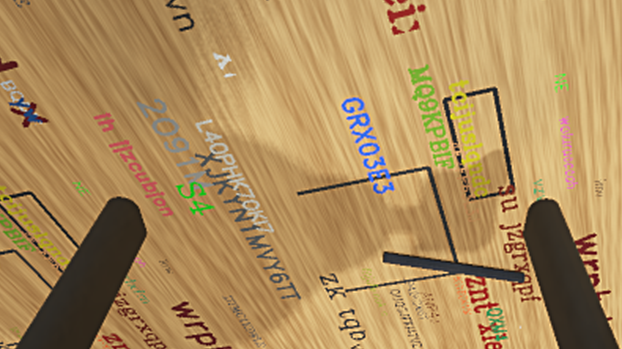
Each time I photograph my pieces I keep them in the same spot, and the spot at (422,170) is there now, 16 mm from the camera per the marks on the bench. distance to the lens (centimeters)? That 16 mm doesn't fit this picture. I'd estimate 16 cm.
